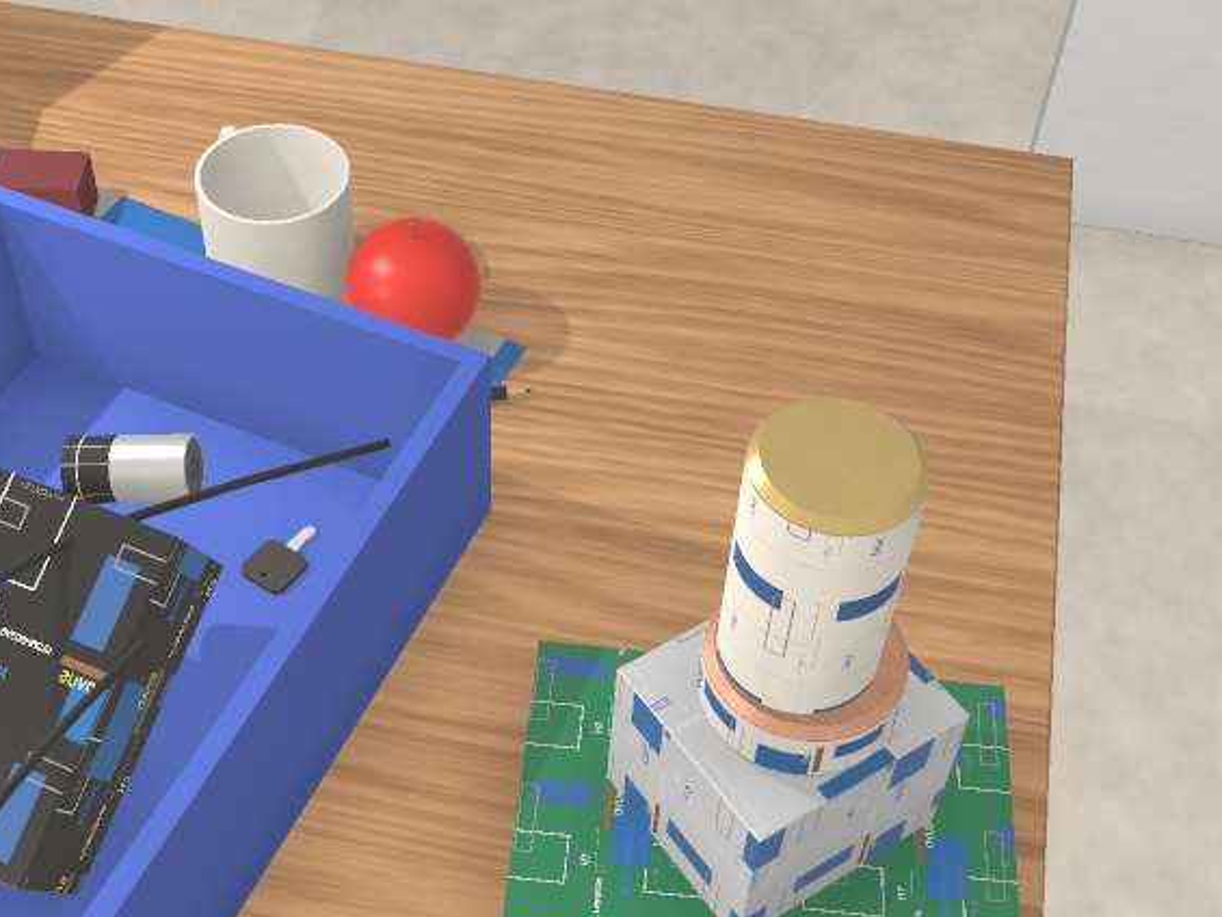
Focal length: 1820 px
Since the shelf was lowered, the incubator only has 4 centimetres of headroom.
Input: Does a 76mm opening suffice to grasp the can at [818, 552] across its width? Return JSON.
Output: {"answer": true}
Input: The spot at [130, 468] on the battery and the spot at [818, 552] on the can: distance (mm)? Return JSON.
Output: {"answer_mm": 365}
